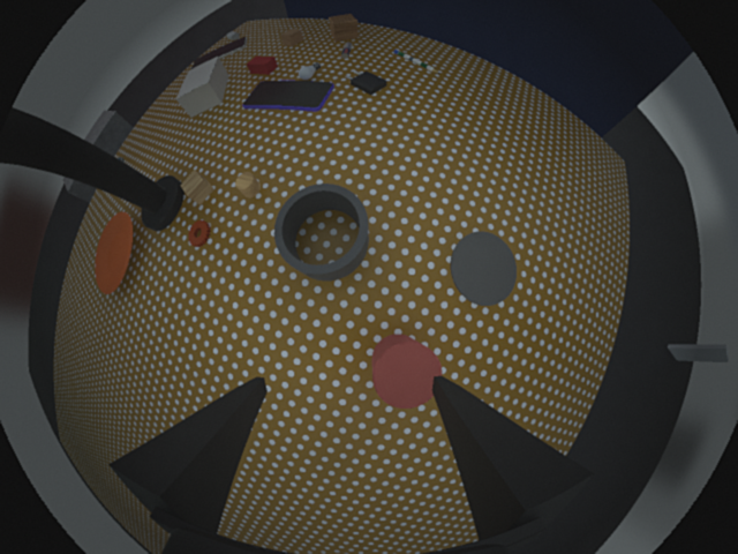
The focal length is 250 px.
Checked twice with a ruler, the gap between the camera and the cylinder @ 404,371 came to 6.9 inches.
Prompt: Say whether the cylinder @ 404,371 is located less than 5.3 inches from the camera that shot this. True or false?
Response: false

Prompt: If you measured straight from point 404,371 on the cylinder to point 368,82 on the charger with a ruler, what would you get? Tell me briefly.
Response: Point 404,371 on the cylinder and point 368,82 on the charger are 15.4 inches apart.

